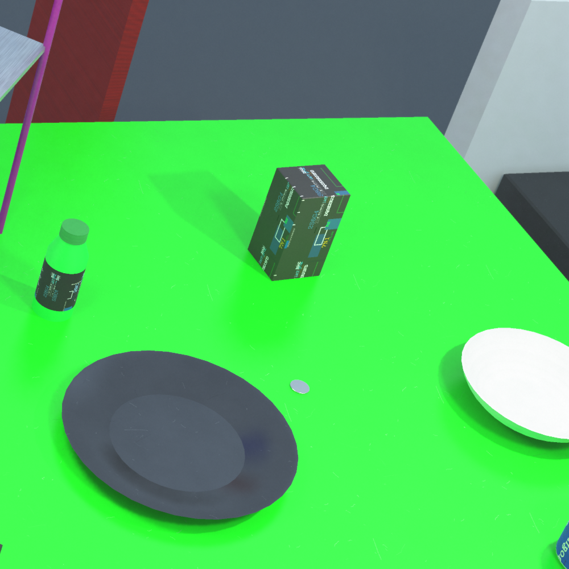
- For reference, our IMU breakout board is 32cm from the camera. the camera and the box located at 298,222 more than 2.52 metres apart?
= no
